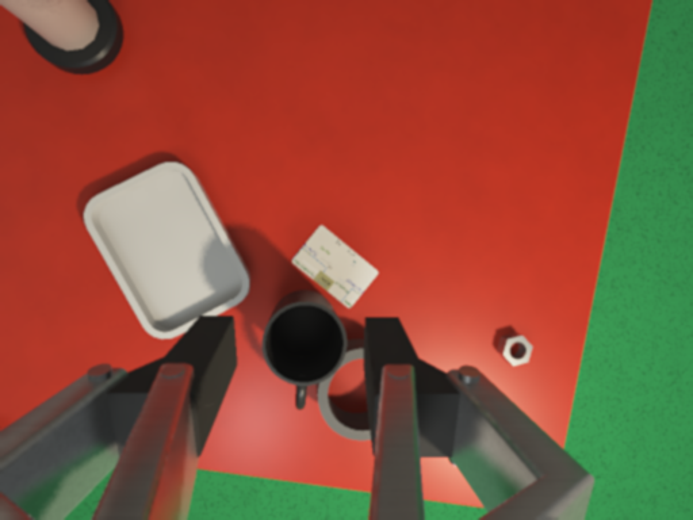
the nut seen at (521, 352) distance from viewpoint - 49.8 centimetres
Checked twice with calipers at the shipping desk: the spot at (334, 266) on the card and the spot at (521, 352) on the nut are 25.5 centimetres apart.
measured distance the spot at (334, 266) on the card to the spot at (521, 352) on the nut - 25.5 centimetres
